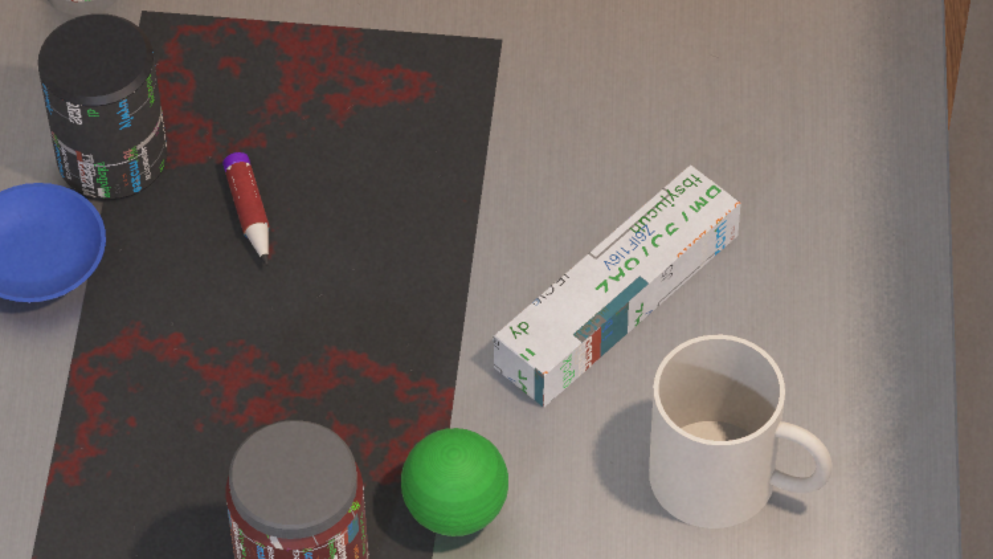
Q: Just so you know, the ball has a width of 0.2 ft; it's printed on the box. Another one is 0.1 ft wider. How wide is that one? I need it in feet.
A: Going by the figure you gave, it's 0.3 ft.
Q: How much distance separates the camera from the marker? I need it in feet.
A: 7.1 ft.
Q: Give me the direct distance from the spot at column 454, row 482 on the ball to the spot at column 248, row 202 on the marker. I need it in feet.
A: I get 0.9 ft.
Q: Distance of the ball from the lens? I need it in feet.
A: It's 6.6 ft away.
